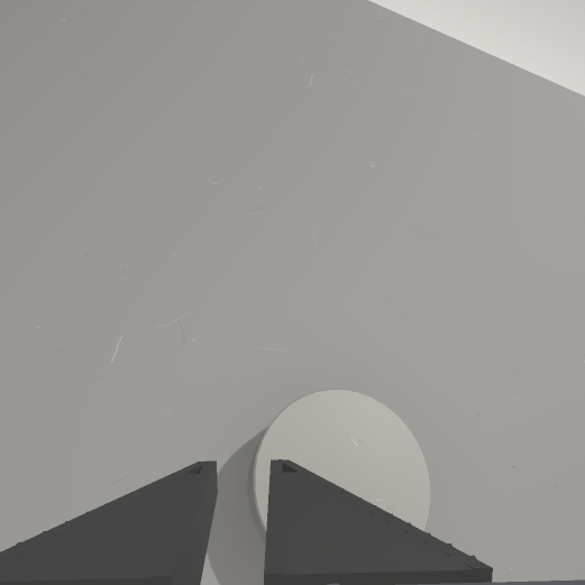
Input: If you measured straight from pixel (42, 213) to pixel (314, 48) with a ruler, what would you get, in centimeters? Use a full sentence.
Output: The vector from pixel (42, 213) to pixel (314, 48) has a length of 18.8 centimetres.
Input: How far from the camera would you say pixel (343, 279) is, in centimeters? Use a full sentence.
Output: The depth of pixel (343, 279) is 19.1 centimetres.
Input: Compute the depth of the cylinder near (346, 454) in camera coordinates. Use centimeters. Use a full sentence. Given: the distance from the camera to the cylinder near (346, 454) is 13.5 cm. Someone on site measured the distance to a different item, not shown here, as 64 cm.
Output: The distance from the camera to the cylinder near (346, 454) is 13.5 centimetres.
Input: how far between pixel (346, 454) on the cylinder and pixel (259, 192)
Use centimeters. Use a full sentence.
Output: As the crow flies, pixel (346, 454) on the cylinder to pixel (259, 192) is 12.5 centimetres.
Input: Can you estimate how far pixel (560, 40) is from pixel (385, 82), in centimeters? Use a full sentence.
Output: The segment joining pixel (385, 82) and pixel (560, 40) has a length of 246.1 centimetres.
